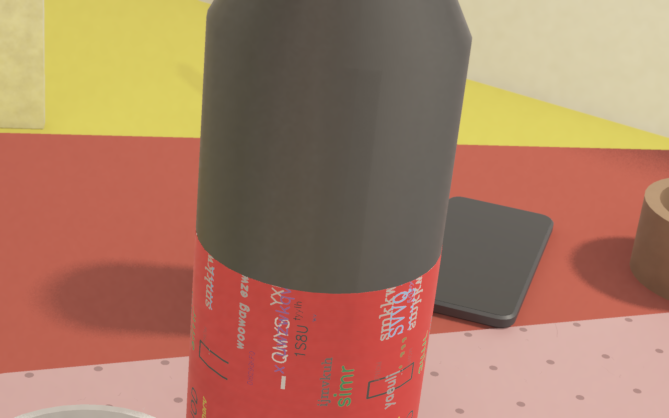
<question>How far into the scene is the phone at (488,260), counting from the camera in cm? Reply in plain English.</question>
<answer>It's about 76.1cm away.</answer>
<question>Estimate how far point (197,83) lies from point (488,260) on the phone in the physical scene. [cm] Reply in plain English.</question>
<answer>Around 299.7cm.</answer>
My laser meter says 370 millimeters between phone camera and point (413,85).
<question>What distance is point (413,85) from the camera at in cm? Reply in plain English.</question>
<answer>Depth: 37cm.</answer>
